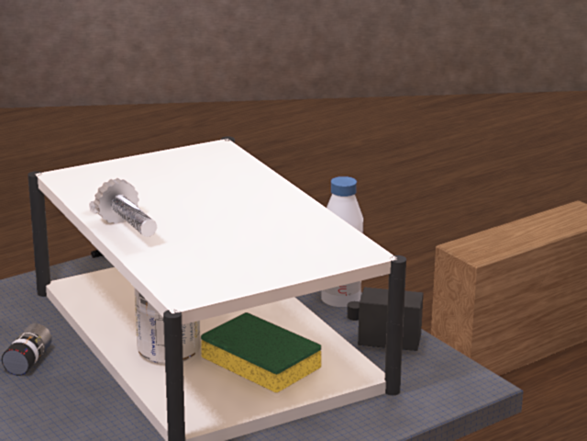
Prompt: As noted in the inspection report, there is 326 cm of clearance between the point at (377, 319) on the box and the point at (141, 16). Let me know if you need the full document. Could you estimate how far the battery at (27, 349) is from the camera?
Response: 145 cm

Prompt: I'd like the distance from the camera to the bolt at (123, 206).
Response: 141 cm

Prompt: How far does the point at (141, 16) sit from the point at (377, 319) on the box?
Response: 326 cm

